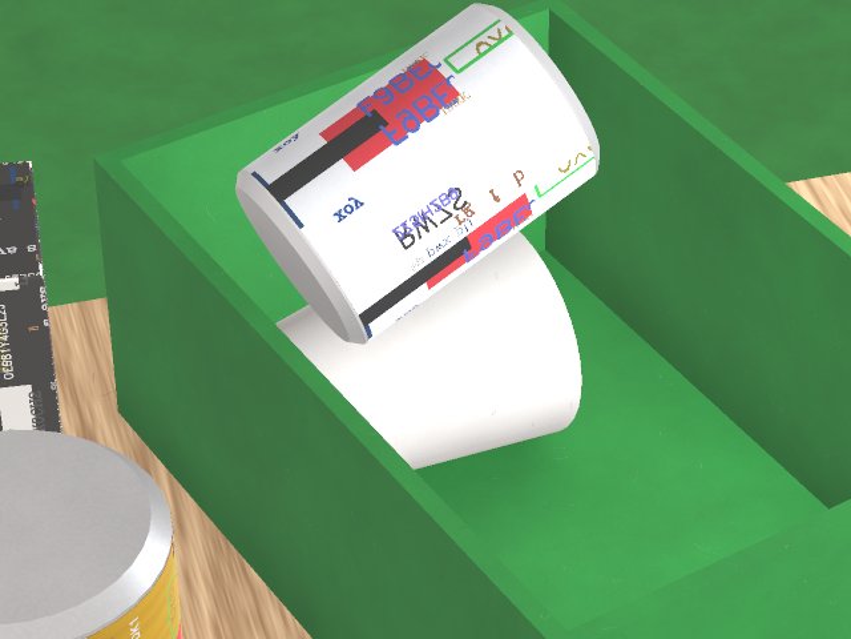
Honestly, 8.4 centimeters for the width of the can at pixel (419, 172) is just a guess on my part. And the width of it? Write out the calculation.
Distance from the camera ≈ 104.5 cm
Opposite edges: (359, 85), (483, 256)
Span in pixels = sqrt((483 - 359)^2 + (256 - 85)^2) = 211 px
Focal length ≈ 3020 px
Actual span = distance from the camera * span in pixels / focal length = 104.5 * 211 / 3020 = 7.3 cm
